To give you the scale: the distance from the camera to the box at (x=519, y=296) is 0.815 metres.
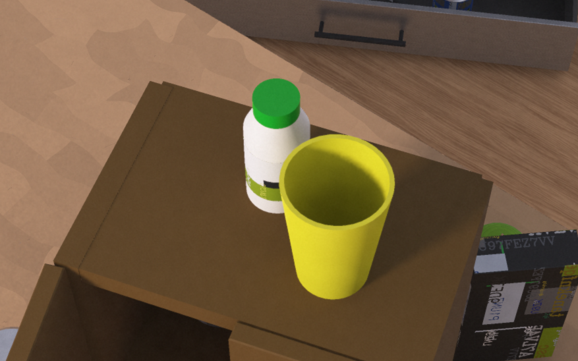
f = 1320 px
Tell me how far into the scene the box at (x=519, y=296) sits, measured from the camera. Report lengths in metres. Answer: 0.815 metres.
